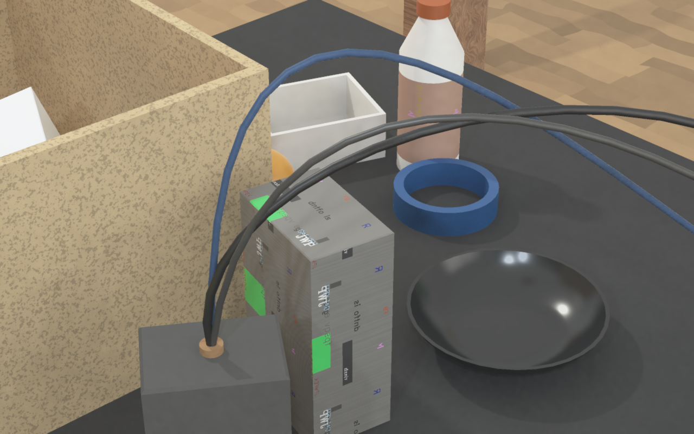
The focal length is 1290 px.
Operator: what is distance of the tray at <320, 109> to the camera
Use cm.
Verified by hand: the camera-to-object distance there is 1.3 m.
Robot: 130
